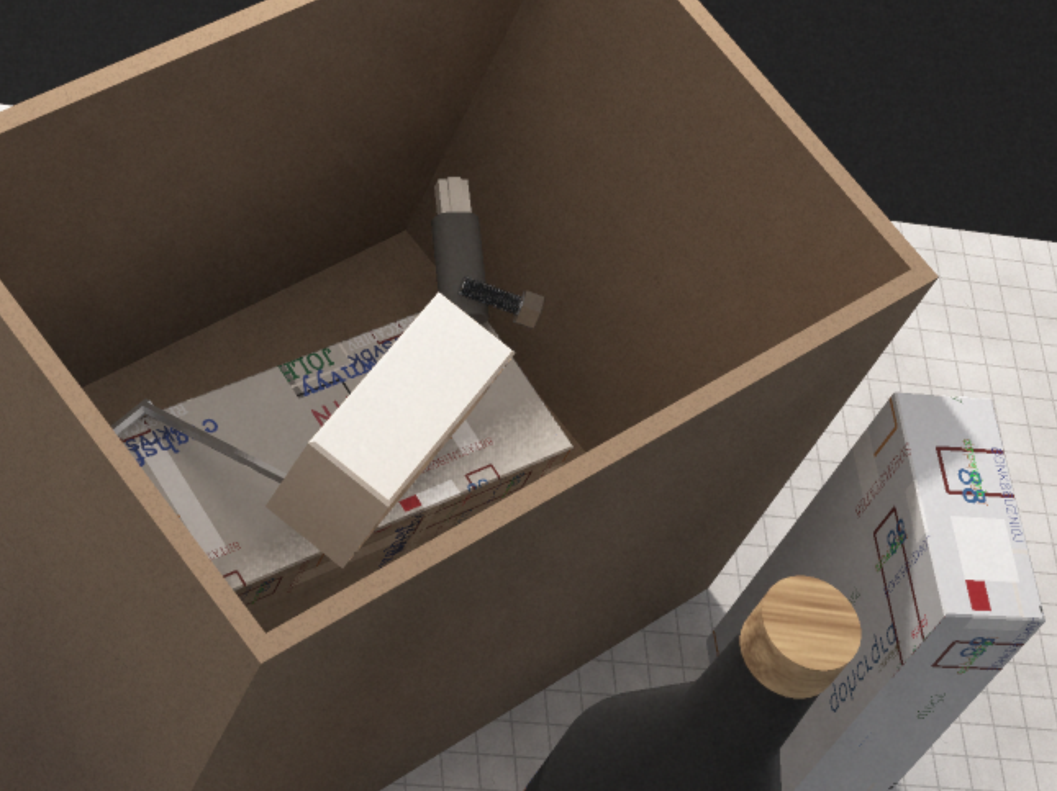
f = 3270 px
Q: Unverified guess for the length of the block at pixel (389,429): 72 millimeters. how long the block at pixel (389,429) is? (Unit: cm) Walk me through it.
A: Distance from the camera: about 109.9 cm
Edges: (302, 534), (475, 323)
Apparent size = sqrt((475 - 302)^2 + (534 - 323)^2) = 273 px
Actual size = distance from the camera * apparent size / focal length = 109.9 * 273 / 3270 = 9.2 cm
